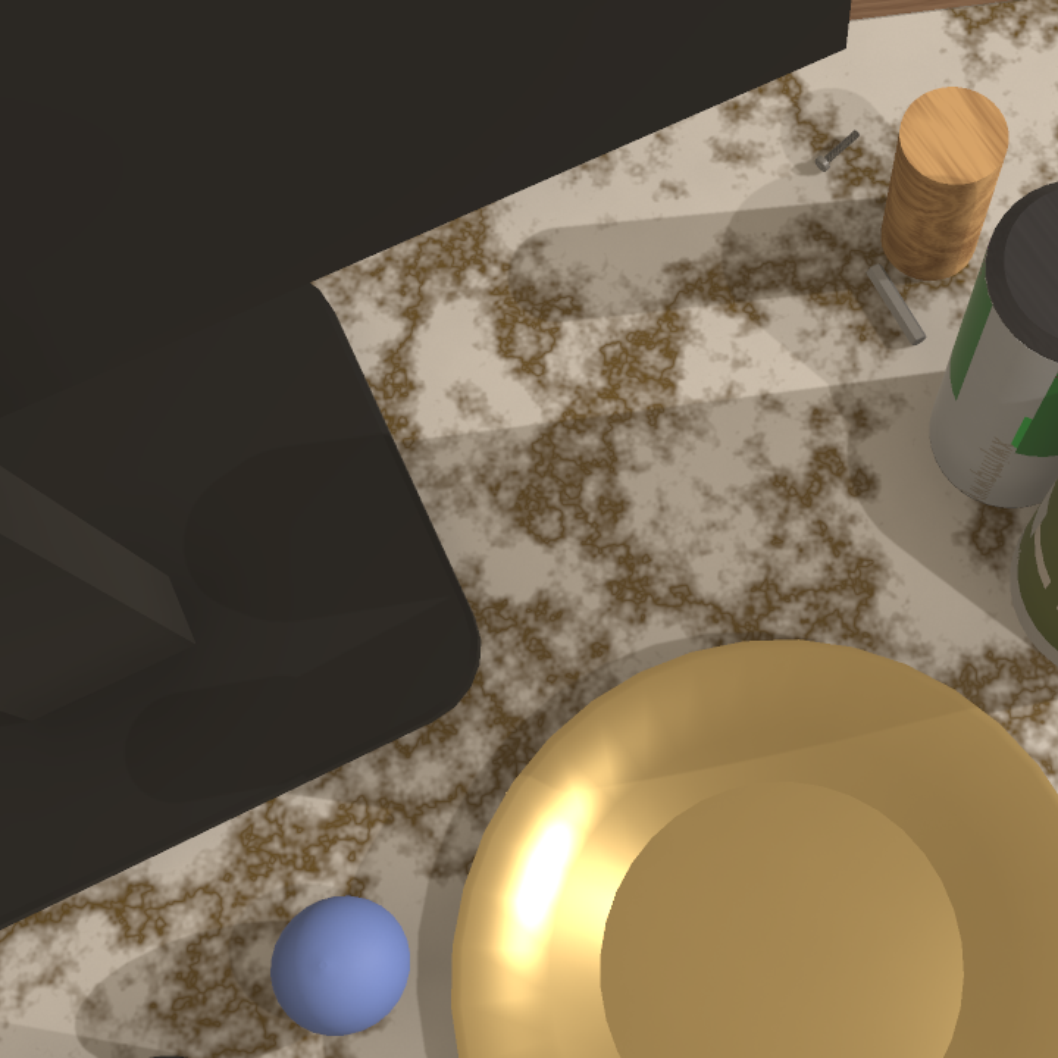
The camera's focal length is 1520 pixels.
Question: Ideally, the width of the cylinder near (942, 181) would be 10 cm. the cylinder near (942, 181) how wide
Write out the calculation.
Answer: Distance from the camera: about 47.8 cm
Edge pixels: (892, 173), (993, 194)
Apparent size = sqrt((993 - 892)^2 + (194 - 173)^2) = 103 px
Real size = distance from the camera * apparent size / focal length = 47.8 * 103 / 1520 = 3.2 cm
